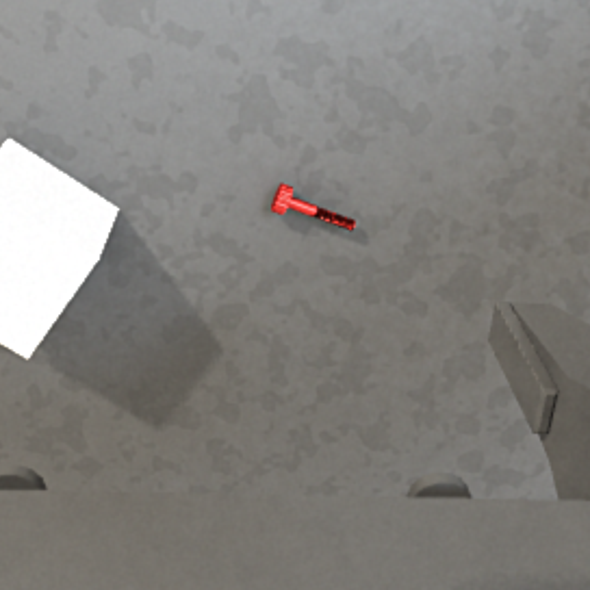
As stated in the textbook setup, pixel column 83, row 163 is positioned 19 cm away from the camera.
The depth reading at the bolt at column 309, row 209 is 19 cm.
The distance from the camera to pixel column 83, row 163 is 19 cm.
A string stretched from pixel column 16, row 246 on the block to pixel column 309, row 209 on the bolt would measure 6 cm.
